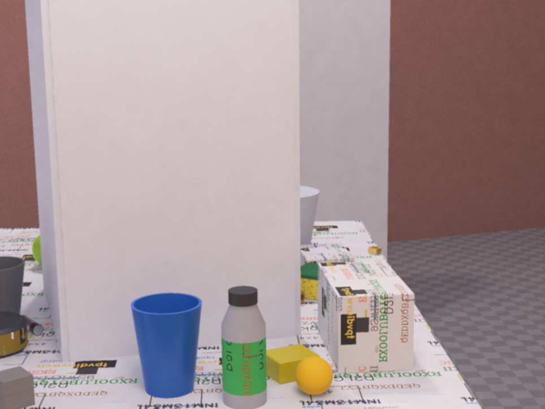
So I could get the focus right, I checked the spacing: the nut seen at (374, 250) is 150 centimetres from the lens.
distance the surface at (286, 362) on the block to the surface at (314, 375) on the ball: 5.3 centimetres
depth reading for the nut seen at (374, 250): 150 centimetres
